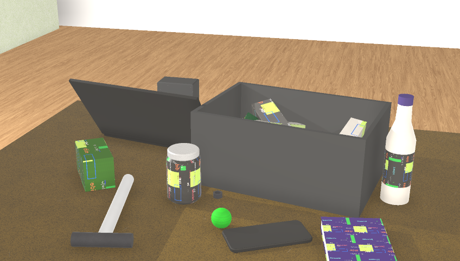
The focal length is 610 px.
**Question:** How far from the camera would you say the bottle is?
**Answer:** 124.1 centimetres

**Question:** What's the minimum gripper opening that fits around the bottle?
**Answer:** 5.9 centimetres

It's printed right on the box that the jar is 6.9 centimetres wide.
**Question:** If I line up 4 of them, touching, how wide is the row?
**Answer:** 27.6 centimetres

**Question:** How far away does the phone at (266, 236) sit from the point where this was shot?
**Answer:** 113.3 centimetres

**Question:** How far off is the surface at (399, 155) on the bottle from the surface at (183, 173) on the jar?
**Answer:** 44 centimetres

